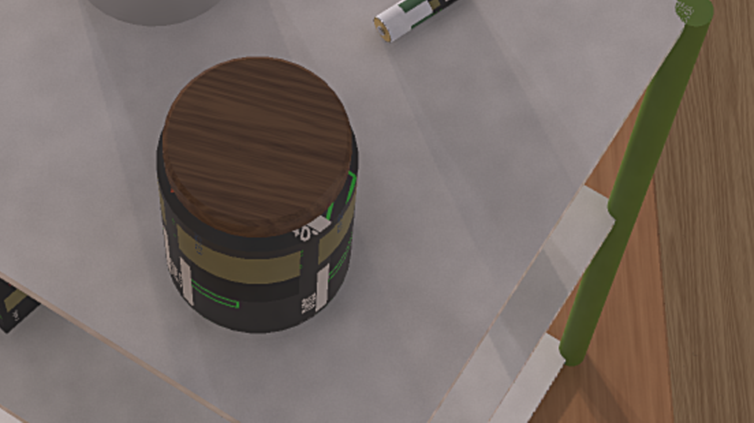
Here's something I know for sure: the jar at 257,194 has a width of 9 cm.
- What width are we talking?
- 9 cm
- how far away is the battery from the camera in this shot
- 114.1 cm
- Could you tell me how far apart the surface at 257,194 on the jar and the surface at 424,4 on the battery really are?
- 22.1 cm
